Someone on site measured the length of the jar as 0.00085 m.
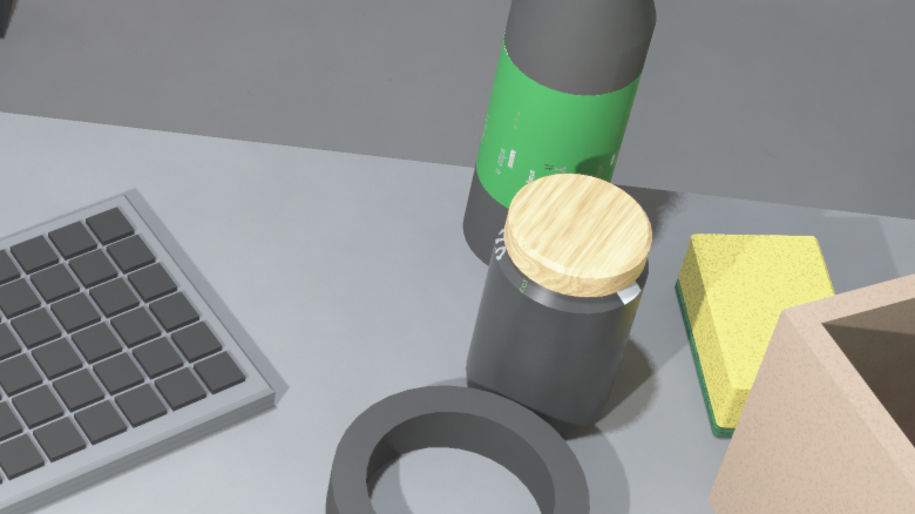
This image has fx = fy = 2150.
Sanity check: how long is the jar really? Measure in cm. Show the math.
0.00085 m can't be right, so I'll go by the picture.
Distance from the camera ≈ 88.3 cm
Opposite edges: (524, 406), (596, 178)
Apparent size = sqrt((596 - 524)^2 + (406 - 178)^2) = 239 px
Physical size = distance from the camera * apparent size / focal length = 88.3 * 239 / 2150 = 9.8 cm
